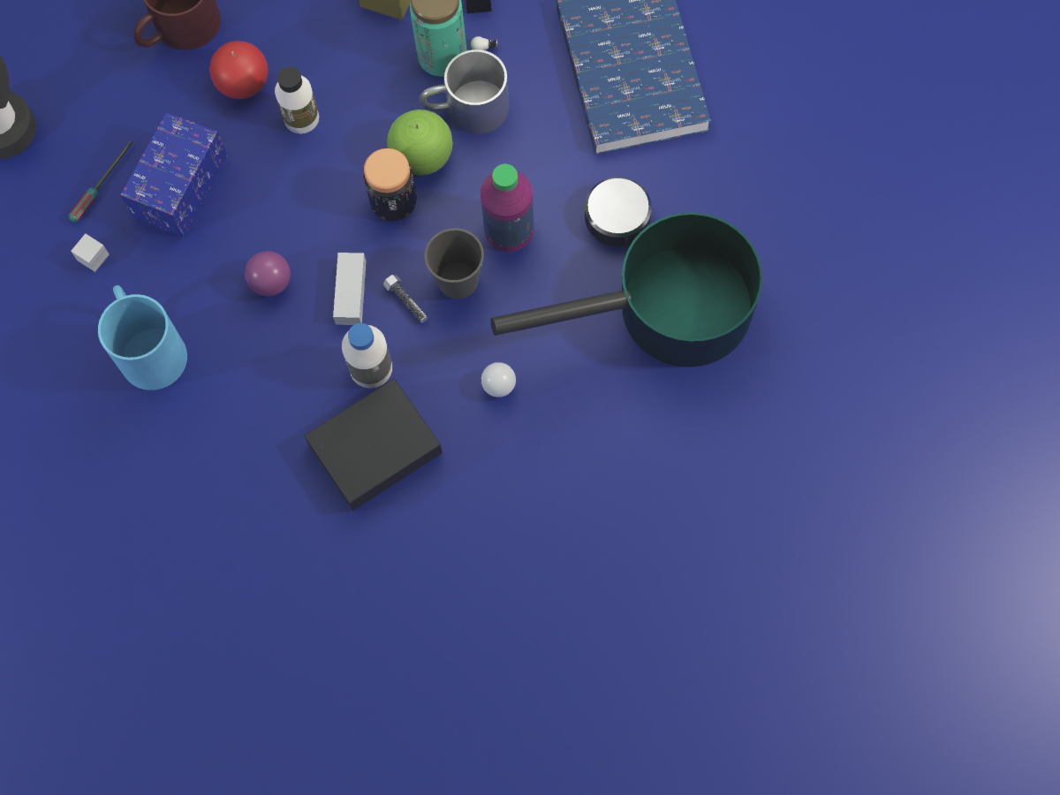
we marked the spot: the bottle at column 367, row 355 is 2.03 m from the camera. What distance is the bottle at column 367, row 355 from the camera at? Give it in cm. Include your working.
Distance from the camera = 203.0 cm (as stated)
Answer: 203.0 cm
